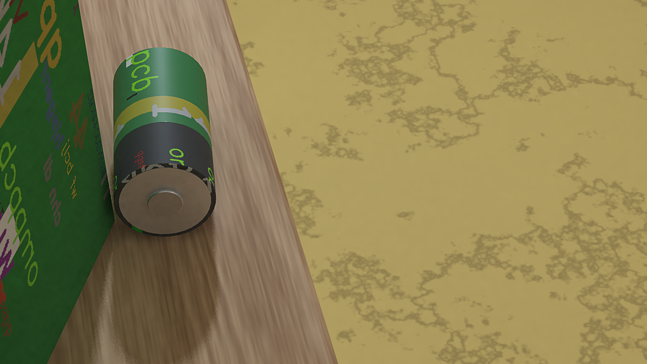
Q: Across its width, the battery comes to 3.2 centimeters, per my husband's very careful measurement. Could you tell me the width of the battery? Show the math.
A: Real span = 3.2 cm (from the question)
There's nothing to calculate: the width is 3.2 cm.
